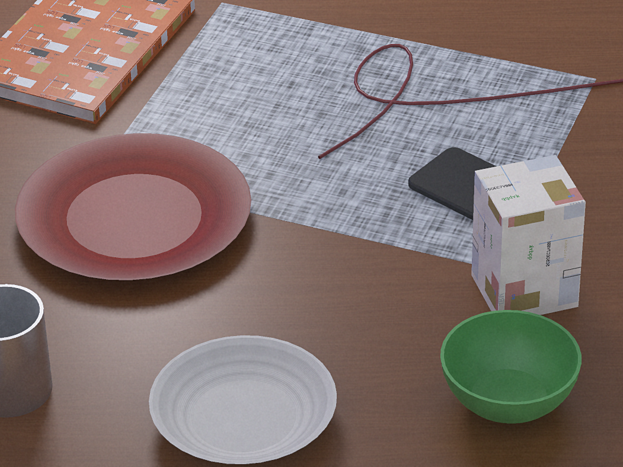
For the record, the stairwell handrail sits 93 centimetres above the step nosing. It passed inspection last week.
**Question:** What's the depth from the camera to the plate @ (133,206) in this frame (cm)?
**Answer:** Roughly 224 centimetres

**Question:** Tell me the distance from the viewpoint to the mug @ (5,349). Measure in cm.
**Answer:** Roughly 198 centimetres

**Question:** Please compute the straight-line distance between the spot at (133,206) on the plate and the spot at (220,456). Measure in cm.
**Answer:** Roughly 36 centimetres

